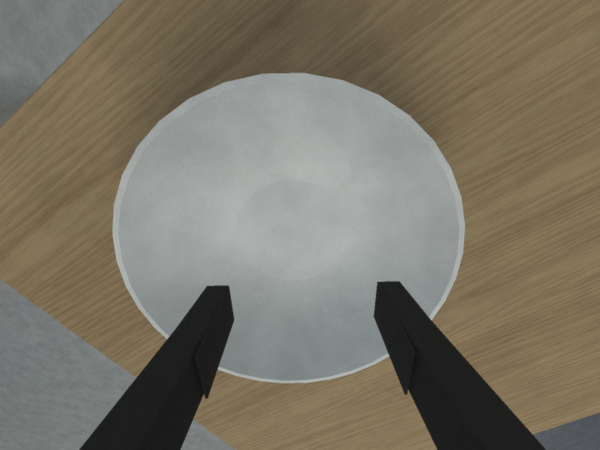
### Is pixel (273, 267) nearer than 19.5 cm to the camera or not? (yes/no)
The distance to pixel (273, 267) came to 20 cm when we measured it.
No

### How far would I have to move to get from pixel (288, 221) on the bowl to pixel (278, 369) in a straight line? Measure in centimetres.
11.2 cm

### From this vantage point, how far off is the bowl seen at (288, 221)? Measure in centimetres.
18.4 cm

